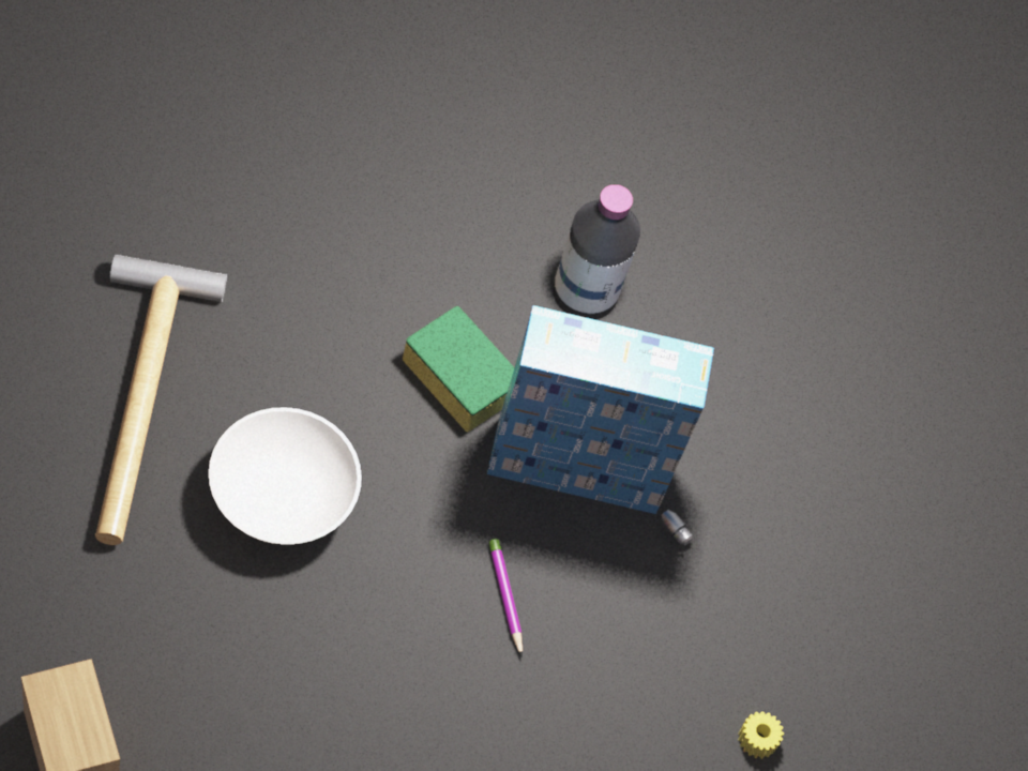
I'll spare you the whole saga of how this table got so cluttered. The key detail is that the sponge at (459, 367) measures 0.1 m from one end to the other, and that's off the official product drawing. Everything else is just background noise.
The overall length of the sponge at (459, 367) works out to 0.1 m.
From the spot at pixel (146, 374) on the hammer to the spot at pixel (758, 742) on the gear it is 0.6 m.
